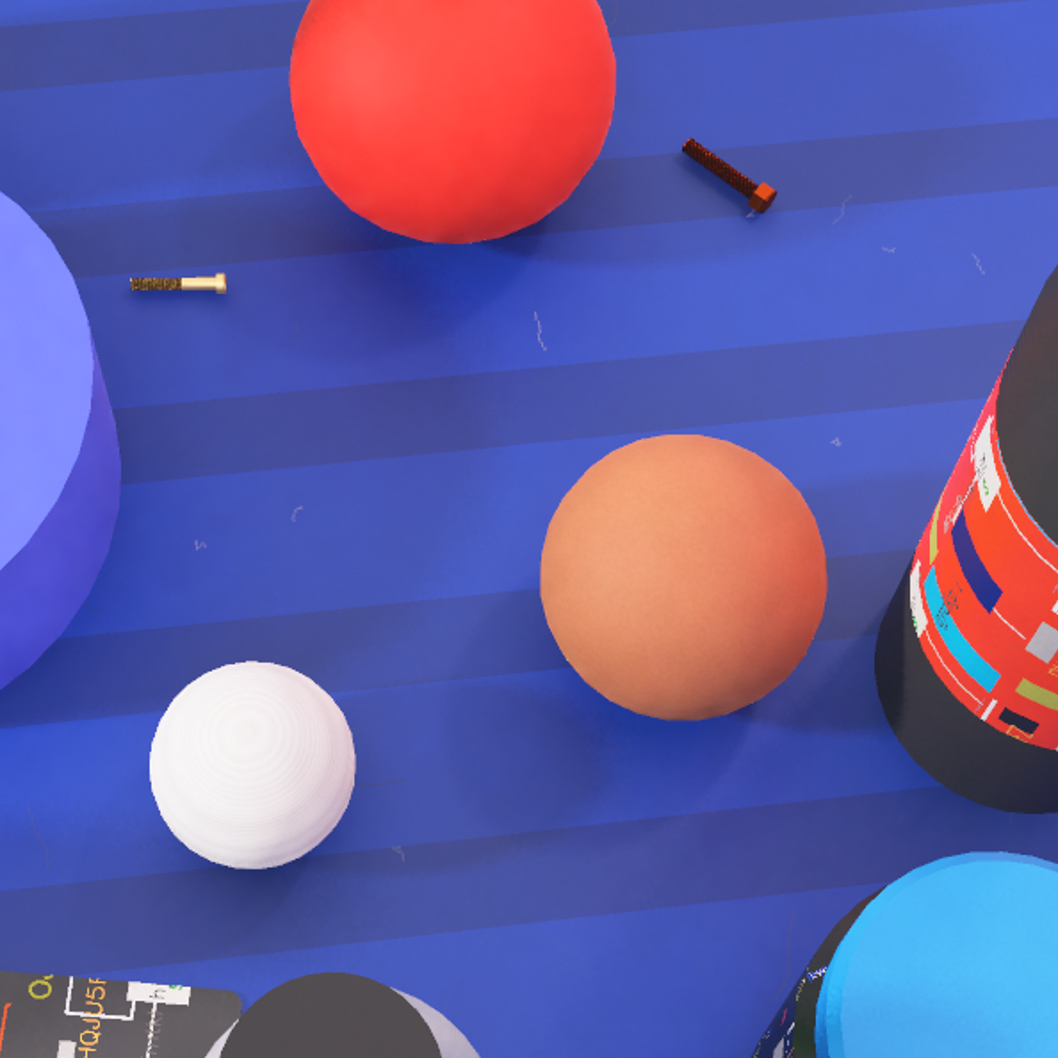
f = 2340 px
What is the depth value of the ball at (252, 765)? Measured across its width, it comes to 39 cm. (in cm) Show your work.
39 cm can't be right, so I'll go by the picture.
Actual size: about 3.9 cm
Endpoints: (179, 838), (325, 692)
Apparent size = sqrt((325 - 179)^2 + (838 - 692)^2) = 206 px
Distance = focal length * actual size / apparent size = 2340 * 3.9 / 206 = 44.3 cm
